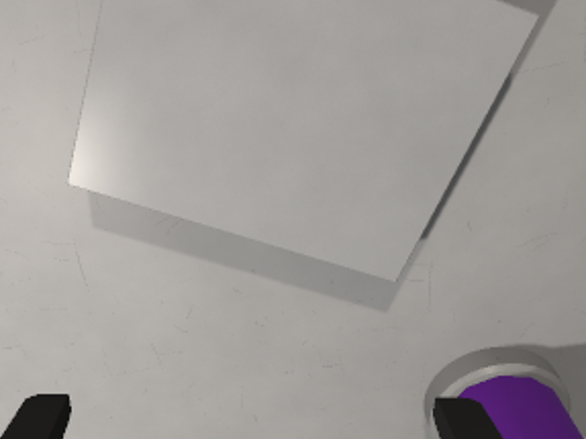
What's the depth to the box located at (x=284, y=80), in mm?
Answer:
About 281mm
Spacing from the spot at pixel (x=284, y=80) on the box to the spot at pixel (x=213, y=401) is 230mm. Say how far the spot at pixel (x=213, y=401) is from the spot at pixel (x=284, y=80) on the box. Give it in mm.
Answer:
230mm
